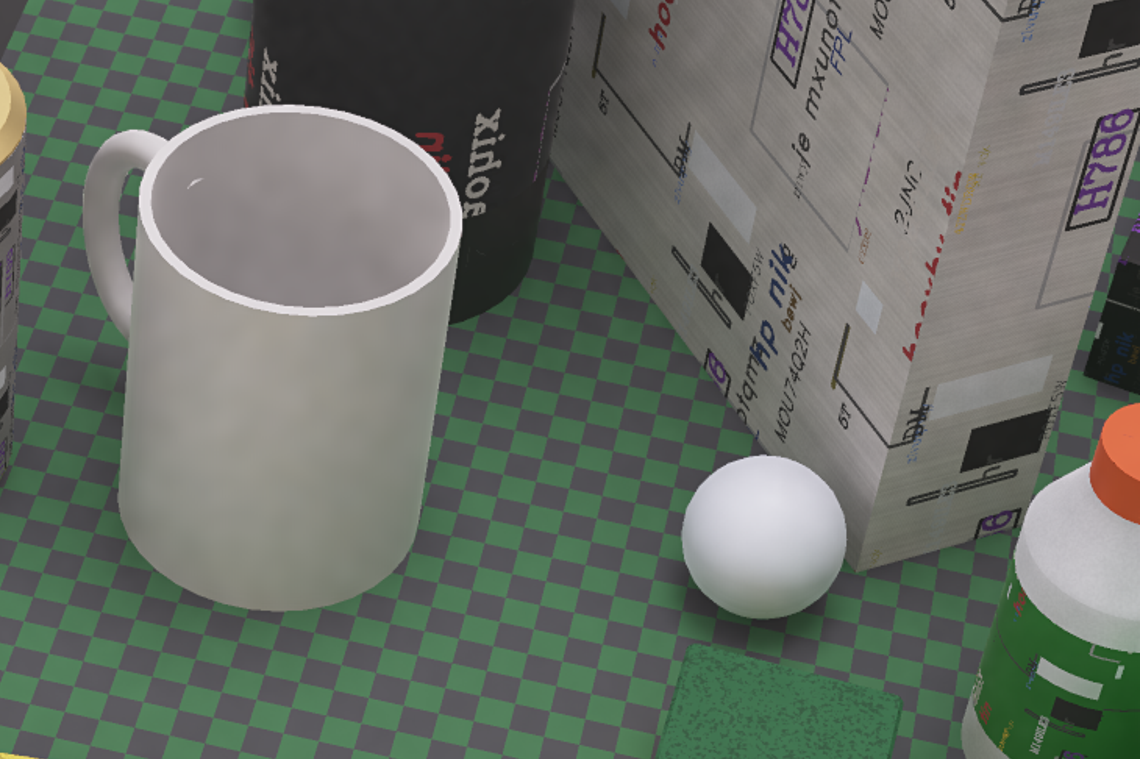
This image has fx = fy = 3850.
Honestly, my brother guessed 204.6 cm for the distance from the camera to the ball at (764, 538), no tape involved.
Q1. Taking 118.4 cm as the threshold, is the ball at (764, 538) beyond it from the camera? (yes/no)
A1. No

